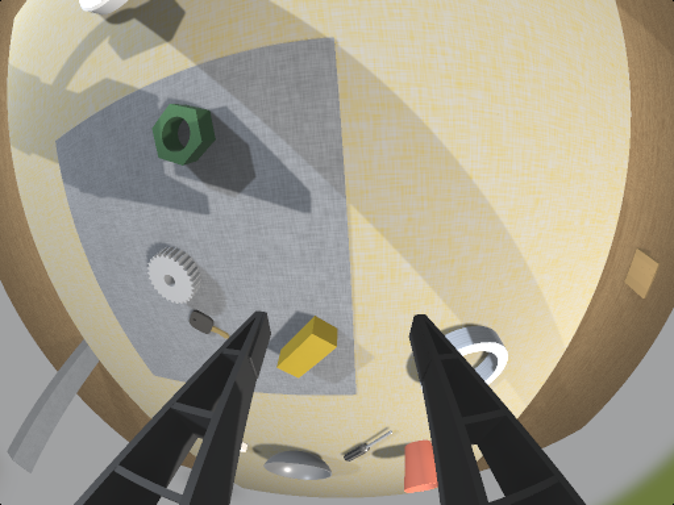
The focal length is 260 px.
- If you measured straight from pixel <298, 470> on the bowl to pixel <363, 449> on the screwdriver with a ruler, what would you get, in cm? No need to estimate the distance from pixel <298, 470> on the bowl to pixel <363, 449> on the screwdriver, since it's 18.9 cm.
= 18.9
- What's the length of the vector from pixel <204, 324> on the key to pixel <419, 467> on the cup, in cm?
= 39.8
